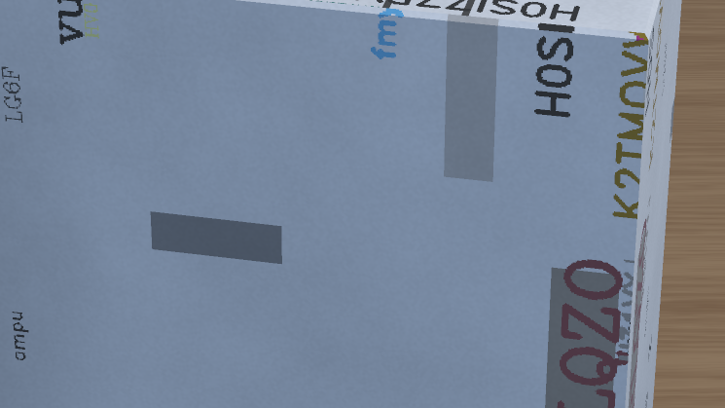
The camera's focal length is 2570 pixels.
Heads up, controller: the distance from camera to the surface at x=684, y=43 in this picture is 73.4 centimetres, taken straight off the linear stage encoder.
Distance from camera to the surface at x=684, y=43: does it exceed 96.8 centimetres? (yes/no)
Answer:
No
